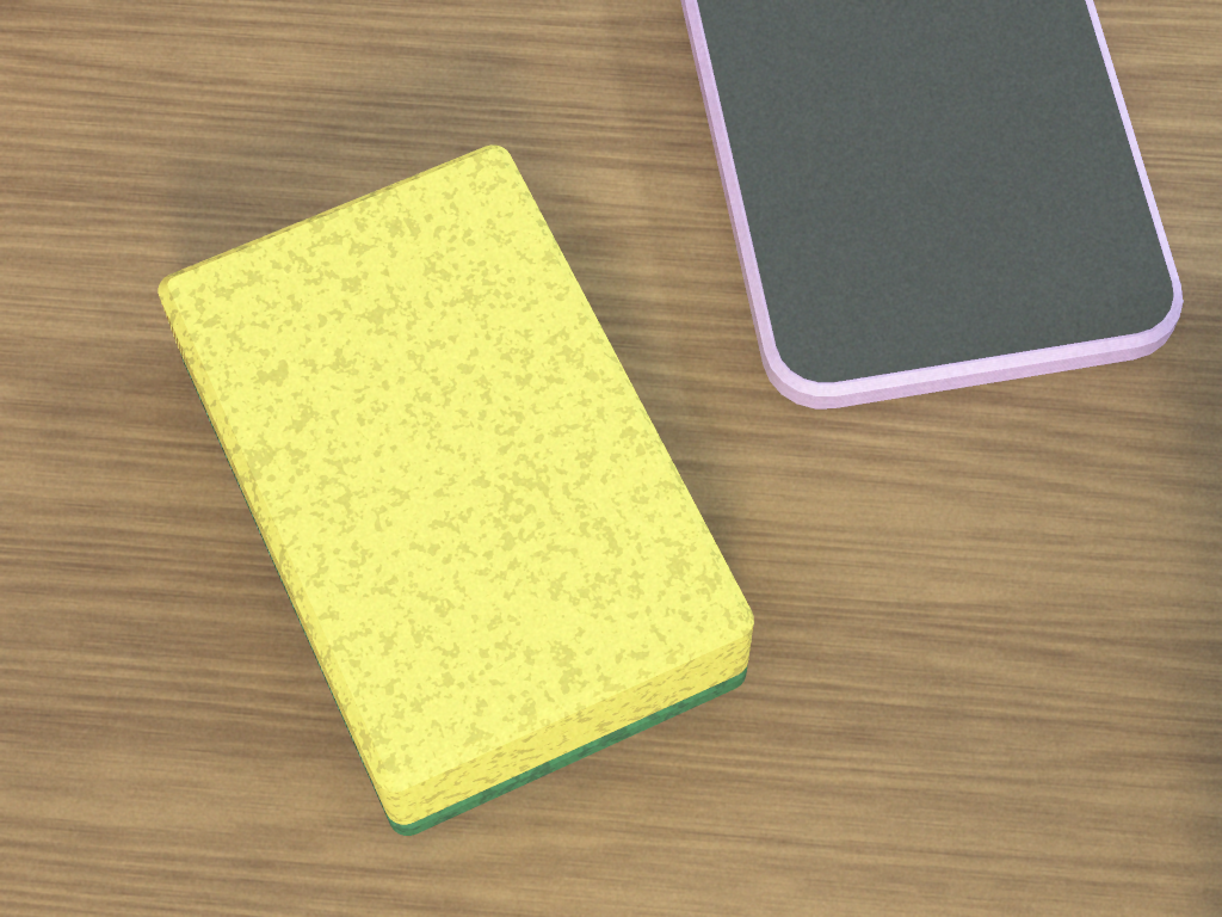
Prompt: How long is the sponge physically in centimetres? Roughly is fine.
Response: 10 centimetres.

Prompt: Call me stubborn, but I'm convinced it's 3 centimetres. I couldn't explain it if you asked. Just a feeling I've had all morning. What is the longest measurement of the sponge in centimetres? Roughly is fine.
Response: 10 centimetres.

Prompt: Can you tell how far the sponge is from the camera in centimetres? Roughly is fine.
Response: 40 centimetres.

